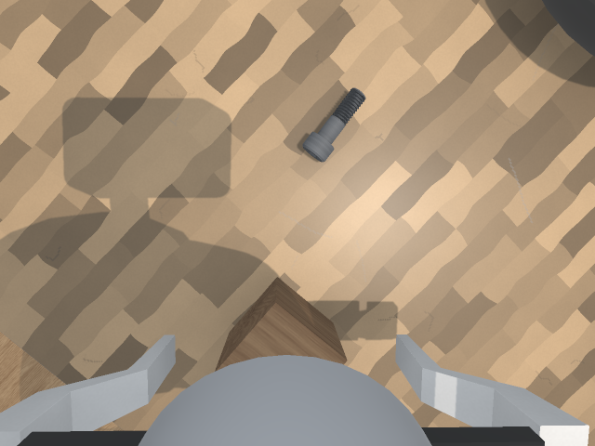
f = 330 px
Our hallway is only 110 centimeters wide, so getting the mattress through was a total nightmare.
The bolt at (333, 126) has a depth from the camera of 14.1 centimeters.
